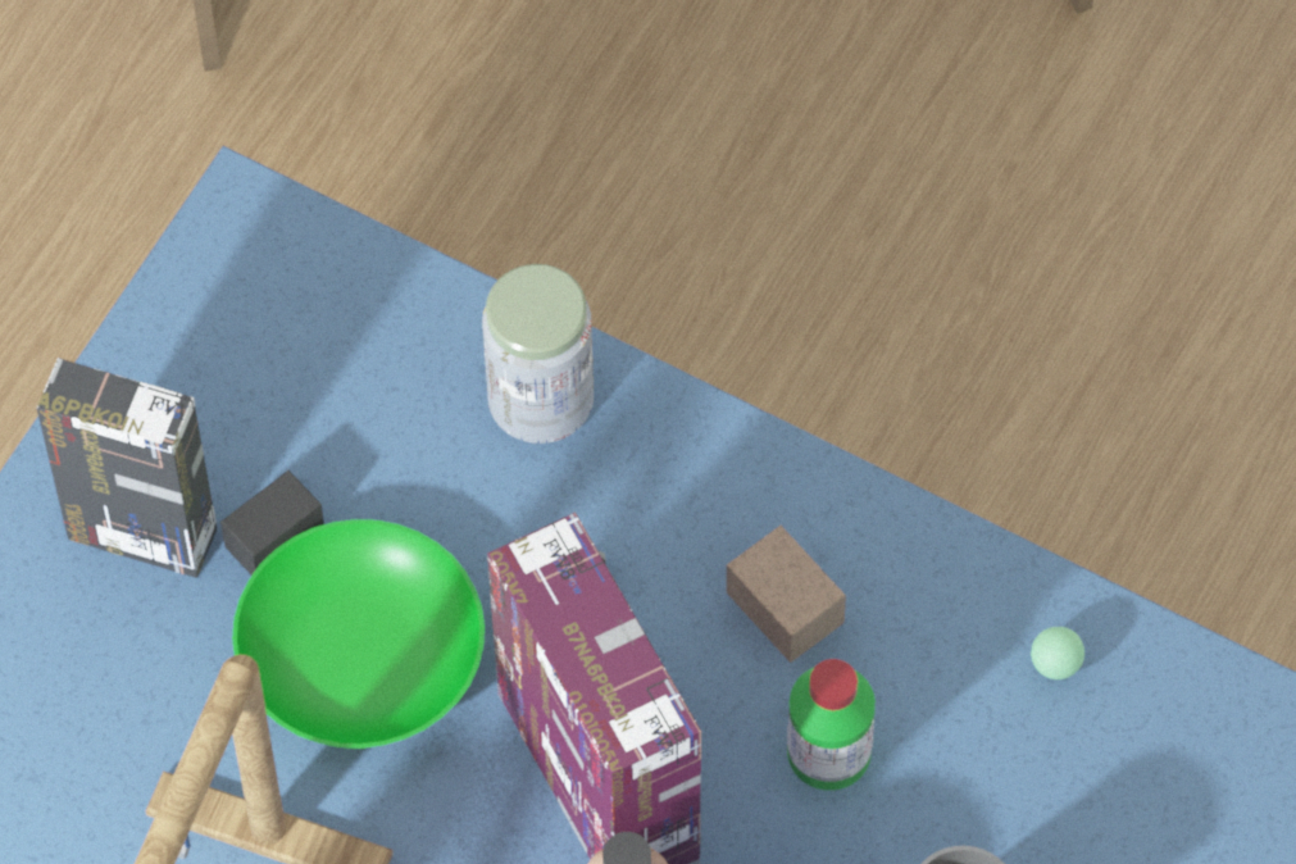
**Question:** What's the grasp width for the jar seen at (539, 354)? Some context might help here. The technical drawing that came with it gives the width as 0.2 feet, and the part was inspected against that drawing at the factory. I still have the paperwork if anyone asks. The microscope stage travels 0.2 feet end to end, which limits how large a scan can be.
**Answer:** 0.2 feet

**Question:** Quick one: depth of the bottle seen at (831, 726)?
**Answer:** 9.6 feet

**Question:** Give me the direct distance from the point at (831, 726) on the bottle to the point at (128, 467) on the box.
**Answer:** 1.4 feet

